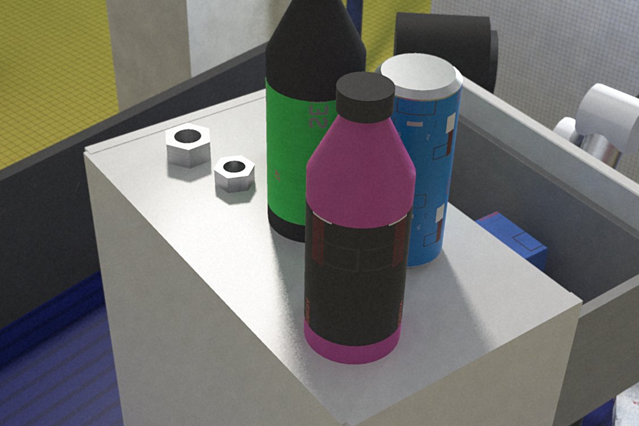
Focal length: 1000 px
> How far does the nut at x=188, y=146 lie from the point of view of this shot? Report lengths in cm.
73.6
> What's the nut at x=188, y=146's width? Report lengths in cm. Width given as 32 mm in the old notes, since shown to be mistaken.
3.1
